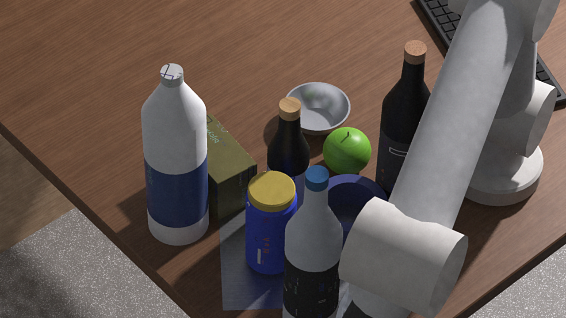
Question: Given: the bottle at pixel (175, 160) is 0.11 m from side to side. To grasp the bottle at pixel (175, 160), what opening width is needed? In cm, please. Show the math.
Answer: Physical span ≈ 11.0 cm (your figure)
No estimate is needed, so the answer is 11.0 cm.
